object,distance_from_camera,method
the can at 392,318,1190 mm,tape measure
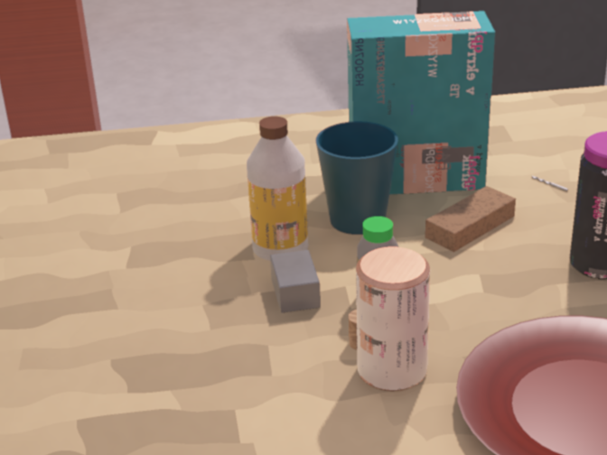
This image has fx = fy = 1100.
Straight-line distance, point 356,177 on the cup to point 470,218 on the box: 170 mm.
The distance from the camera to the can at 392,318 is 1190 mm.
